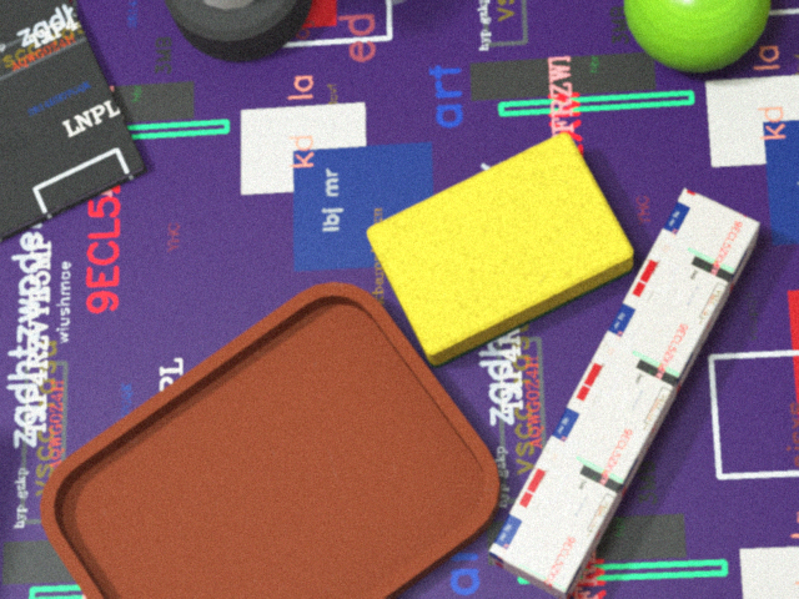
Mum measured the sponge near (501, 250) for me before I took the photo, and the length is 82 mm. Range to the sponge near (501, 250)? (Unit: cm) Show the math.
Actual size = 8.2 cm (from the question)
Endpoints: (398, 300), (605, 198)
Apparent size = √((605 − 398)² + (300 − 198)²) = 231 px
Focal length ≈ 1960 px
Distance from the camera = focal length × actual size / apparent size = 1960 × 8.2 / 231 = 69.6 cm
